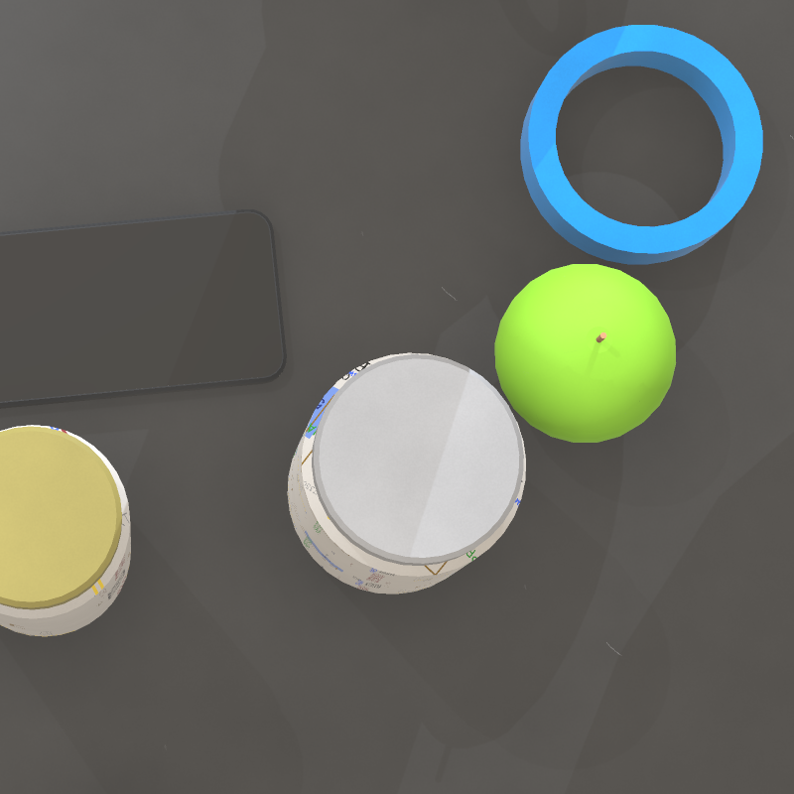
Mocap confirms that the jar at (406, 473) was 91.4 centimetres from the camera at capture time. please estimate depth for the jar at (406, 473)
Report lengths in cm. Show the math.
Distance from the camera = 91.4 cm (from the question)
No estimate is needed, so the answer is 91.4 cm.
